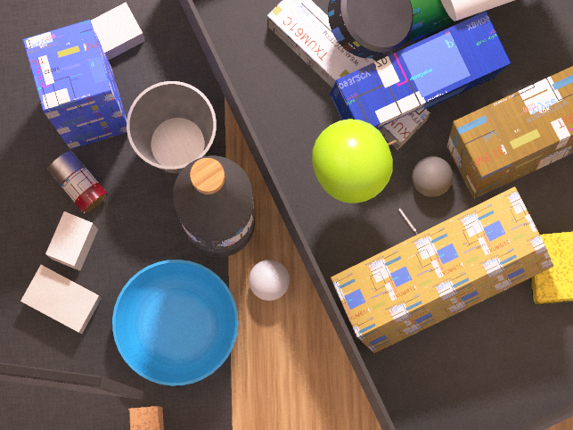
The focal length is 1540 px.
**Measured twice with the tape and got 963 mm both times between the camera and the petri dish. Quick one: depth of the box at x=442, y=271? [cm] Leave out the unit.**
154

